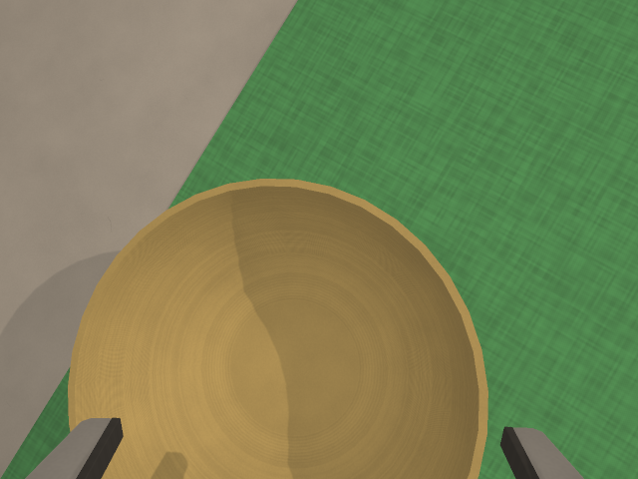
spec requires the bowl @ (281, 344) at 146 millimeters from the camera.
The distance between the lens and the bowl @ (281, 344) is 219 millimeters.
